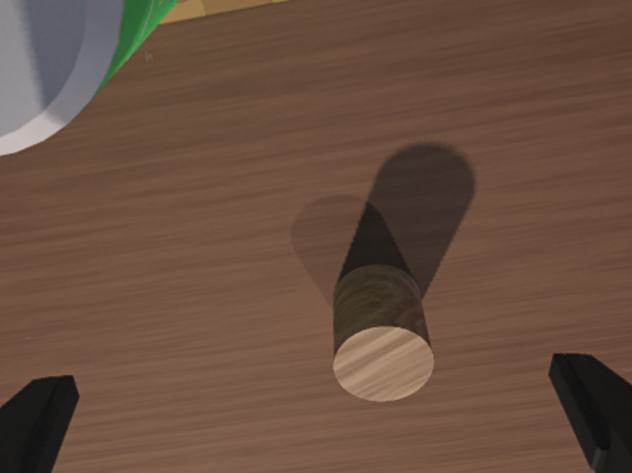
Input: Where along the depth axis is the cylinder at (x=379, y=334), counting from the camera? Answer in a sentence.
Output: I'd say 234 mm.
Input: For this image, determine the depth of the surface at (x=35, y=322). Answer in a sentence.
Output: The camera is 284 mm from the surface at (x=35, y=322).
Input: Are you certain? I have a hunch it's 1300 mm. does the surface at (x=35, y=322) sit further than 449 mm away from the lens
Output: No
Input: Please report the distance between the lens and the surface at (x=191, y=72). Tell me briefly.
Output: Maybe 224 mm.
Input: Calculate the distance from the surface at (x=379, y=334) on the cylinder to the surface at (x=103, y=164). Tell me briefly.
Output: Just about 121 mm.
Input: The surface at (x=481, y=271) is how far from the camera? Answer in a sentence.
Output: The depth is 268 mm.
